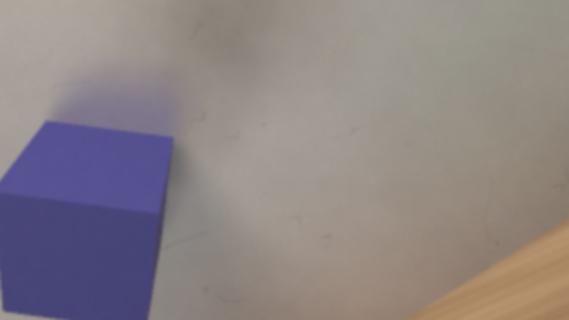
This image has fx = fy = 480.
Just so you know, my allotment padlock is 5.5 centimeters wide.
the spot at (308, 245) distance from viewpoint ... 20.2 centimeters
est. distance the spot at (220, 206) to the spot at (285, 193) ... 2.5 centimeters
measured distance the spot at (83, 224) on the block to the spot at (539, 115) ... 15.4 centimeters
